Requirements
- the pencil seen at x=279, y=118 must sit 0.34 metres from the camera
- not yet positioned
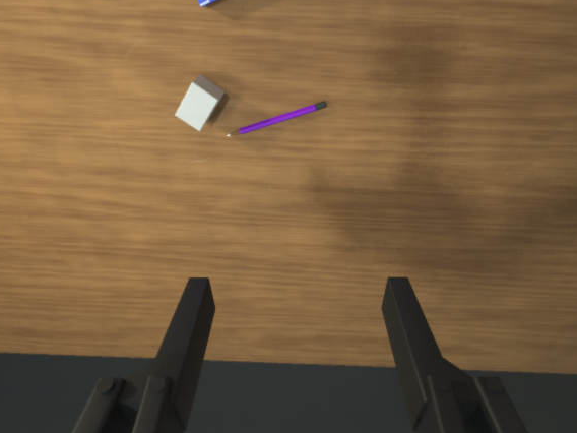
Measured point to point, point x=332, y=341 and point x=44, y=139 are 0.507 metres apart.
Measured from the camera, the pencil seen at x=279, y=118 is 0.377 metres away.
